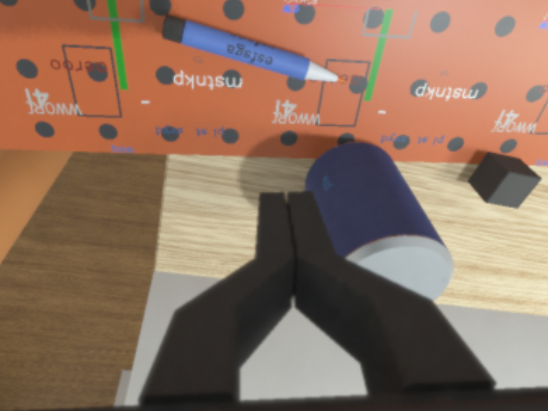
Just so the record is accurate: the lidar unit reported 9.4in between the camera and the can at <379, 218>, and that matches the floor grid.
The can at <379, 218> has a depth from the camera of 9.4in.
